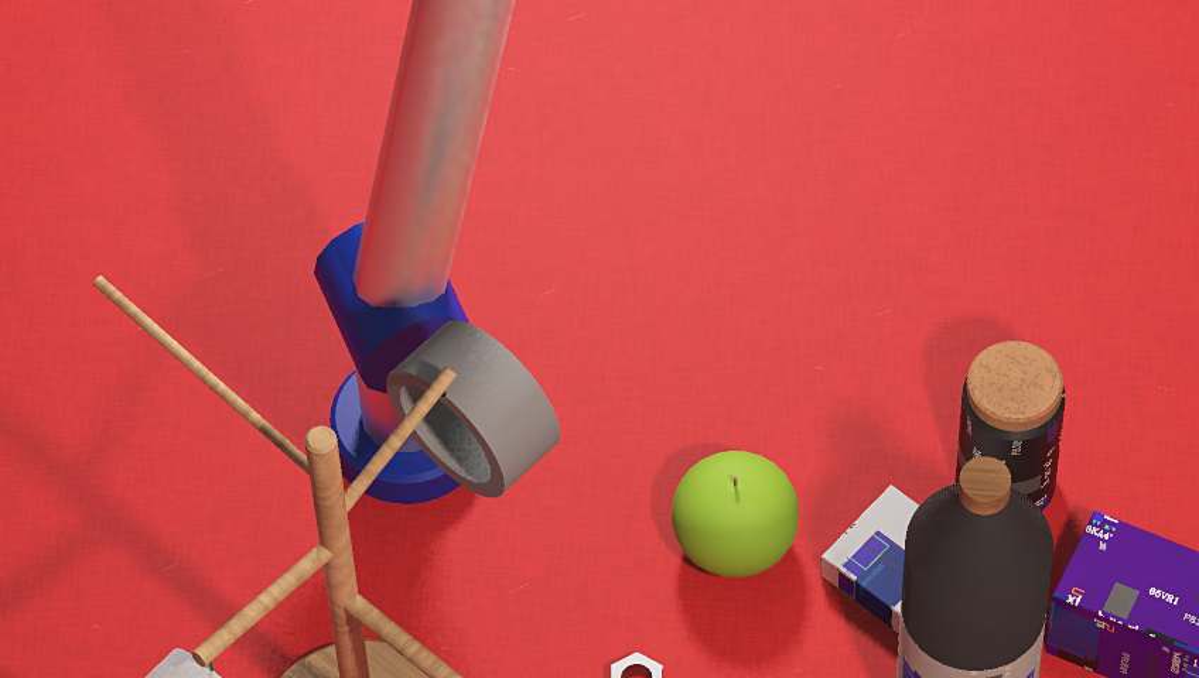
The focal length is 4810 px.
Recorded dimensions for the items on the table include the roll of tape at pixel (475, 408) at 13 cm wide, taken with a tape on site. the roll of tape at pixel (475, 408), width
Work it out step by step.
Physical size ≈ 13.0 cm (your figure)
There's nothing to calculate: the width is 13.0 cm.
